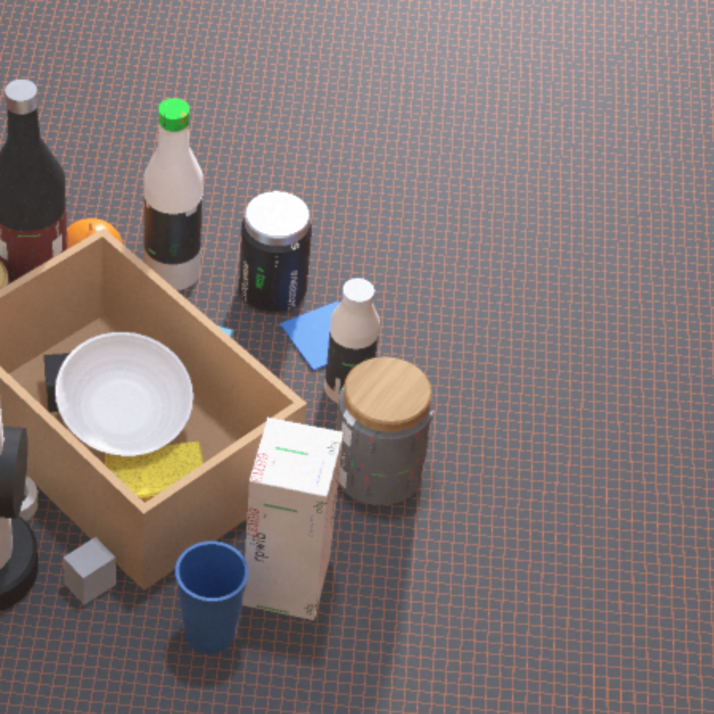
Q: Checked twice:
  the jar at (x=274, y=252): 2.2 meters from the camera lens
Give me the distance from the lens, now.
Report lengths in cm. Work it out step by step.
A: Distance ~ 220.0 cm (from the question)
Answer: 220.0 cm
